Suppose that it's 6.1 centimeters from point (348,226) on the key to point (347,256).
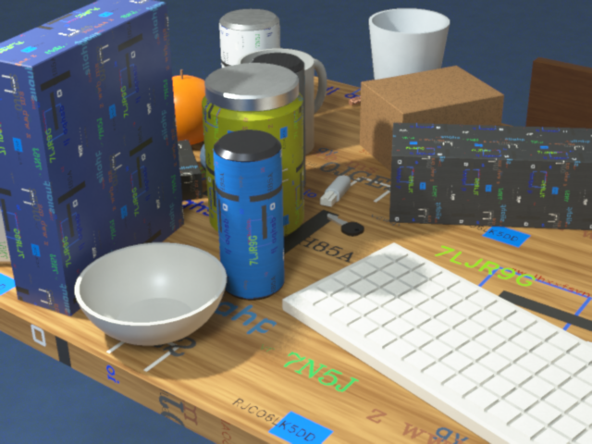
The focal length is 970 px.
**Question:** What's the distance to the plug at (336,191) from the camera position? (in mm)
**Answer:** 1181 mm

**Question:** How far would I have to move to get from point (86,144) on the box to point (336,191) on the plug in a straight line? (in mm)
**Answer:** 348 mm

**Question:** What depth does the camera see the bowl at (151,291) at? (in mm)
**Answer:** 1006 mm

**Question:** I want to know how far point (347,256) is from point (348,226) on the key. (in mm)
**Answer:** 61 mm

